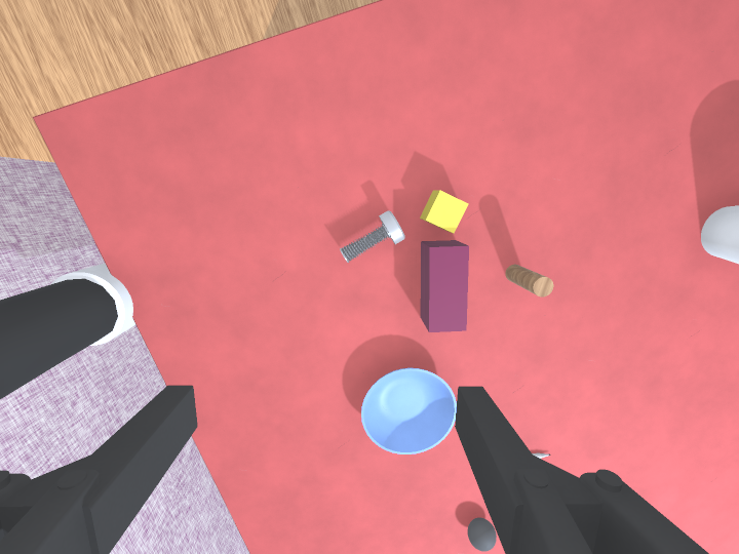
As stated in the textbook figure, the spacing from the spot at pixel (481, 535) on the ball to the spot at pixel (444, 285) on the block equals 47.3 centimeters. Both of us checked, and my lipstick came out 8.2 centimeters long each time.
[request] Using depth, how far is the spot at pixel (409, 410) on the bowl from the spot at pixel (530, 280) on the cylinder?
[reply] 29.8 centimeters
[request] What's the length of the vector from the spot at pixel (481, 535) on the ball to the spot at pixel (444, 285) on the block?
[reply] 47.3 centimeters
